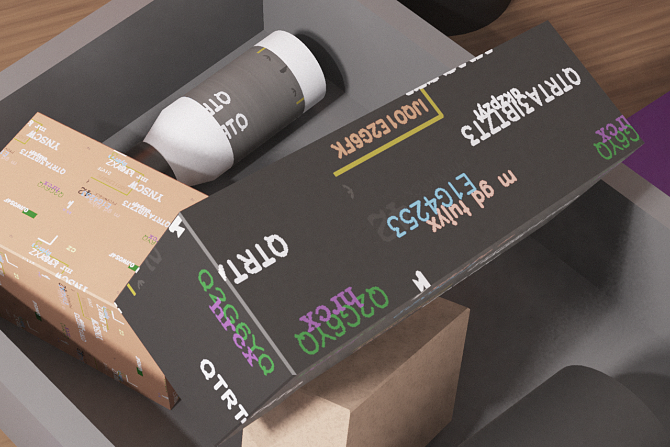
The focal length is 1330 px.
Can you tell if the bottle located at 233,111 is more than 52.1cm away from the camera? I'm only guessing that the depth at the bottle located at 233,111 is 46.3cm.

yes

